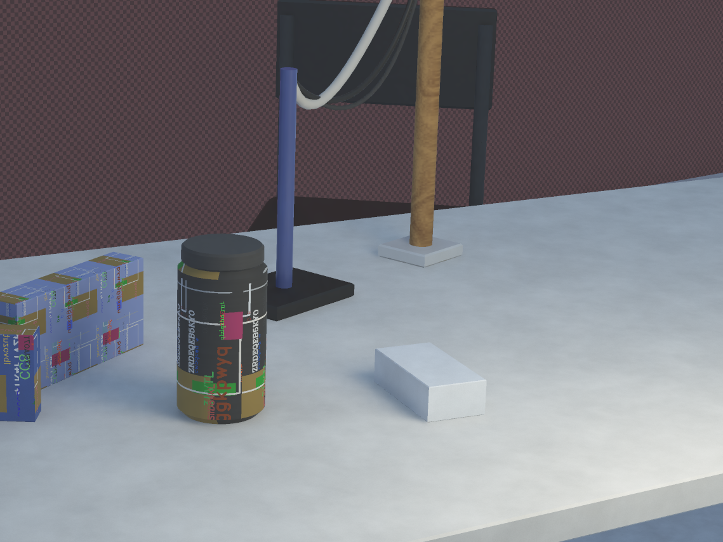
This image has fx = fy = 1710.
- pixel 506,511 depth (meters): 1.28
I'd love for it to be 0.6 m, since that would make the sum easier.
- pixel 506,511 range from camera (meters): 1.28
